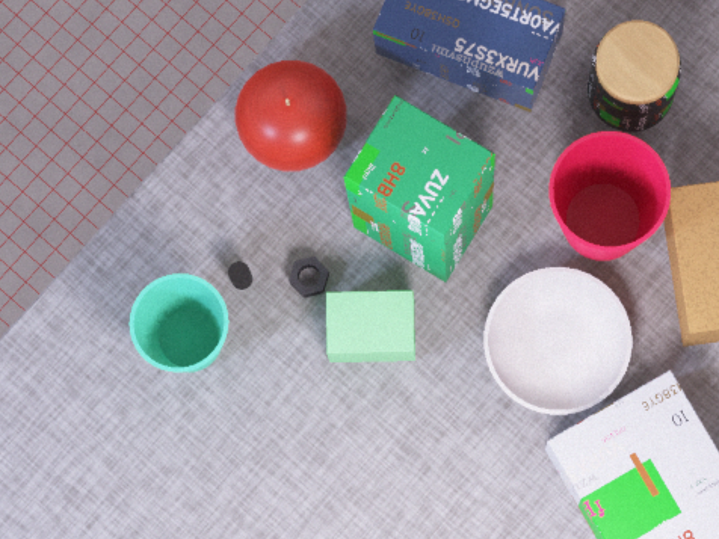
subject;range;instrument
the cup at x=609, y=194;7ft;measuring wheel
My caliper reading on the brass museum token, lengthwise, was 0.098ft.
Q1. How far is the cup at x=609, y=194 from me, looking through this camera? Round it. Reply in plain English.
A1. The cup at x=609, y=194 sits 7ft from the camera.

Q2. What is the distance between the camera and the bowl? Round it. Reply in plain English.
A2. The z-distance from the camera to the bowl is 7ft.

